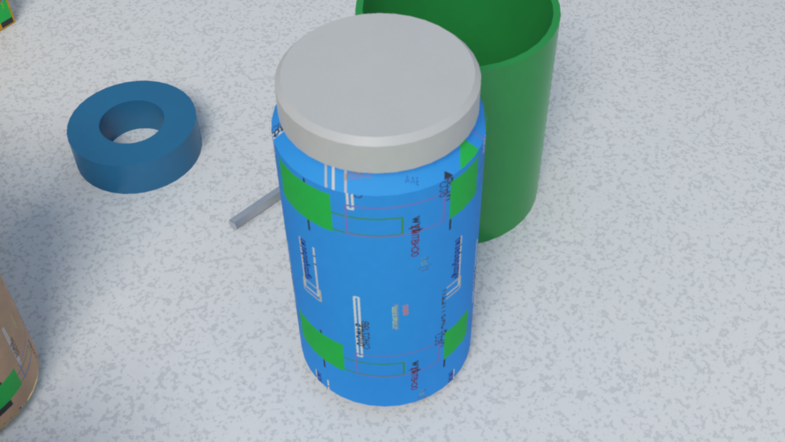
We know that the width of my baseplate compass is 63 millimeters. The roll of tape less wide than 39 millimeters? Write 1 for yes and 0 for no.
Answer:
0
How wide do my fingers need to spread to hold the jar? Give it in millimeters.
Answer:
Something like 68 millimeters.
